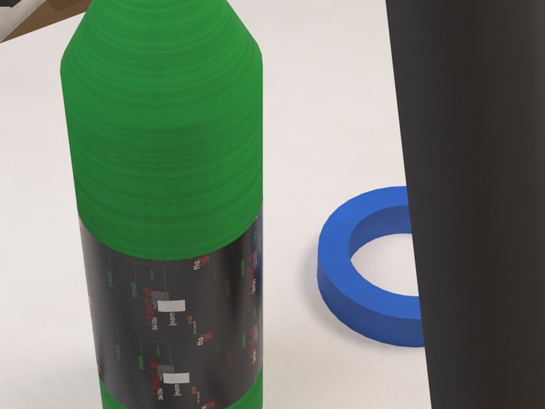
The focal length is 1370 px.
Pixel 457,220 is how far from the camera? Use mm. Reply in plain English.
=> Depth: 378 mm.
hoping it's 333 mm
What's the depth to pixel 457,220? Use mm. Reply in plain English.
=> 378 mm.
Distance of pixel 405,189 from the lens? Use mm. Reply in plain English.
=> I'd estimate 845 mm.
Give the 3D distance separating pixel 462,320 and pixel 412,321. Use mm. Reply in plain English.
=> Roughly 368 mm.
